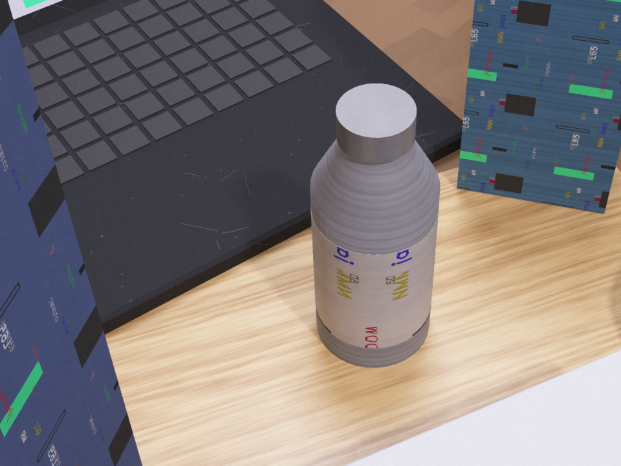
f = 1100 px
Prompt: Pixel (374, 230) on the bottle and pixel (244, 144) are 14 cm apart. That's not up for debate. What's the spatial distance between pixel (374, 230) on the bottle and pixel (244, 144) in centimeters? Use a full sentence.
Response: Measured in 3D, the distance from pixel (374, 230) on the bottle to pixel (244, 144) is 14 cm.

